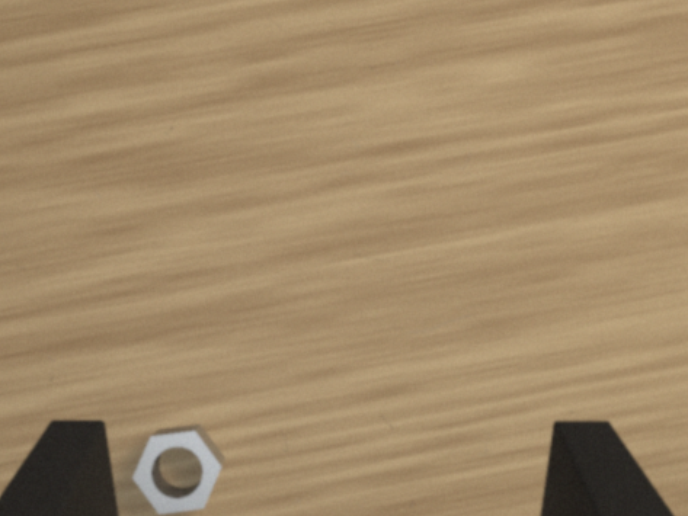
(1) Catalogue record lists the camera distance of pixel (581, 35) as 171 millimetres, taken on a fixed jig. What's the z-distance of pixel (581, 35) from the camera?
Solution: 171 millimetres
